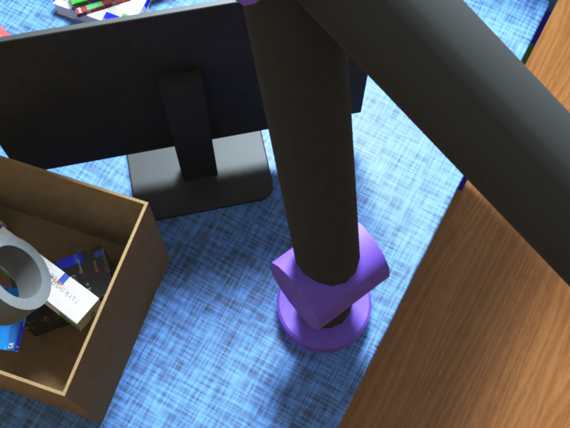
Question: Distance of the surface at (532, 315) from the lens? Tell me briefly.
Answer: About 81.3 in.

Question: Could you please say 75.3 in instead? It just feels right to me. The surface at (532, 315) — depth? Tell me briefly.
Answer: About 81.3 in from the camera.

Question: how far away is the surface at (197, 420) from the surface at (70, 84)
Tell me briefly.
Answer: Around 19.5 in, point to point.

